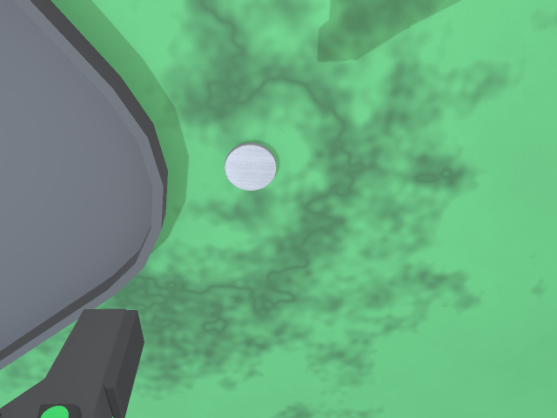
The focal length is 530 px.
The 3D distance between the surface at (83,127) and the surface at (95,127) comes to 0.4 cm.
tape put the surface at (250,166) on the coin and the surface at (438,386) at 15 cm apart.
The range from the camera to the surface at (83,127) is 17.5 cm.
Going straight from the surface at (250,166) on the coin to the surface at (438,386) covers 15 cm.
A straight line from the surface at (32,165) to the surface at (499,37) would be 16.1 cm long.
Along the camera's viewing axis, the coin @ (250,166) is 18.6 cm out.
